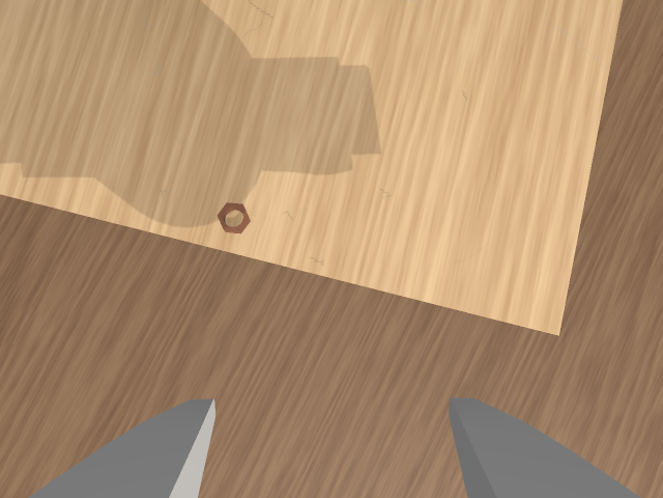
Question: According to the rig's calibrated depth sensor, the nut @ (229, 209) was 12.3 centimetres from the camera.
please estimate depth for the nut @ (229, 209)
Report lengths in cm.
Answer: 12.3

